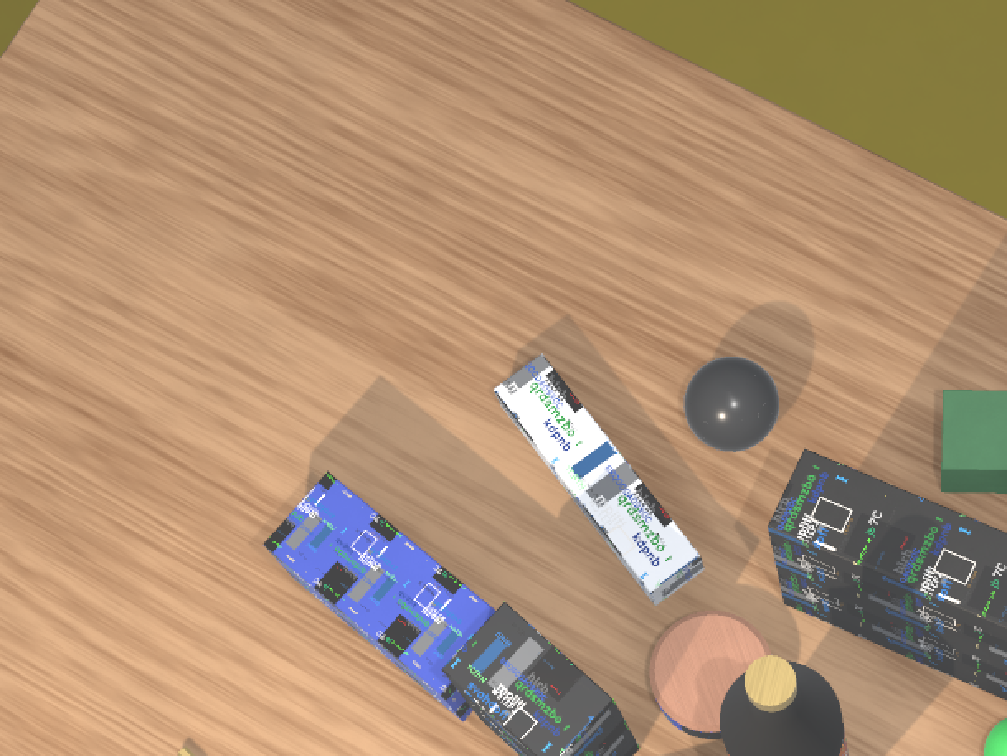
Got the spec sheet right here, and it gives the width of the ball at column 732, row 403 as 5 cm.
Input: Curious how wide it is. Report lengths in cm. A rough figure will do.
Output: 5 cm.
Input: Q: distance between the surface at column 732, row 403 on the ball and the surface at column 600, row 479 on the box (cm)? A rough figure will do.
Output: 8 cm.
